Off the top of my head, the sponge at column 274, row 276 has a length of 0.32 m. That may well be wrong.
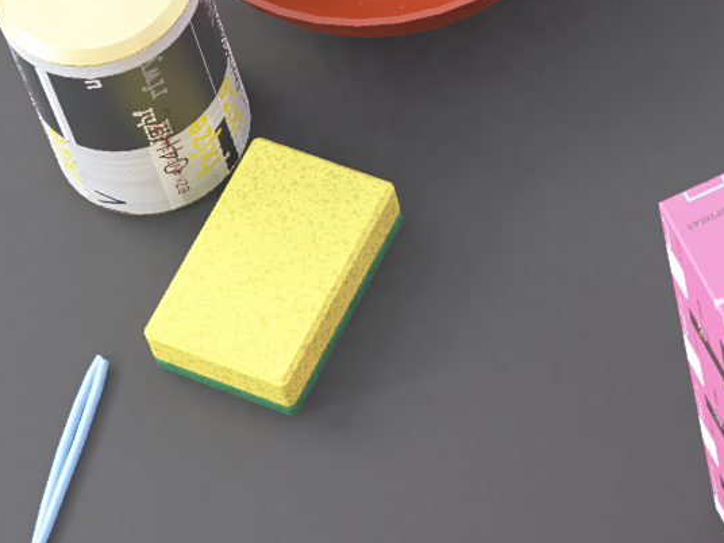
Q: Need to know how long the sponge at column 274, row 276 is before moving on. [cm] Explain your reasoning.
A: Depth ≈ 143.5 cm
Opposite edges: (213, 386), (334, 164)
Span in the image = √((334 − 213)² + (386 − 164)²) = 253 px
Focal length ≈ 3990 px
Actual span = depth × span in the image / focal length = 143.5 × 253 / 3990 = 9.1 cm
